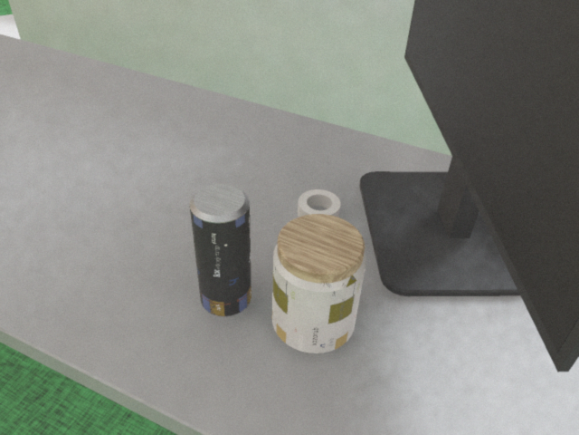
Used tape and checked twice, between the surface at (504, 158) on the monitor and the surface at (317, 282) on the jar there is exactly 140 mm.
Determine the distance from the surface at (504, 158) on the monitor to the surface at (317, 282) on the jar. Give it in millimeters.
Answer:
140 mm
